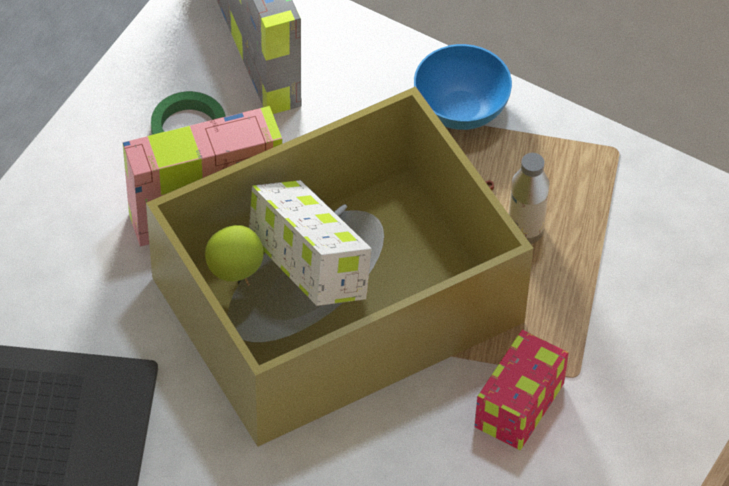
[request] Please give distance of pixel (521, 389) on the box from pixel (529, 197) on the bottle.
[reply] ~0.9 feet
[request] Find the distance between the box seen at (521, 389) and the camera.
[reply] Maybe 11.2 feet.
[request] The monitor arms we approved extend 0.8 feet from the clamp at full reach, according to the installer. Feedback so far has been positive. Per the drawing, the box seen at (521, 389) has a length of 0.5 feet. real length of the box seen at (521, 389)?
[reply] It's 0.5 feet long.
